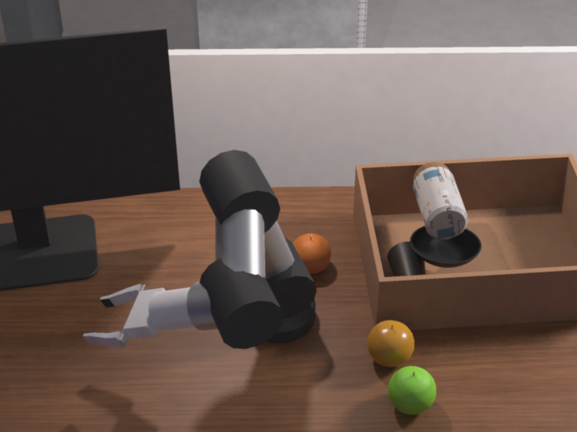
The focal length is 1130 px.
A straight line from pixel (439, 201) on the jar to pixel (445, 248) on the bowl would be 0.1 m long.
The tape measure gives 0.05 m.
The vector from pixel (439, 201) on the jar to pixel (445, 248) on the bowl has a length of 0.05 m.
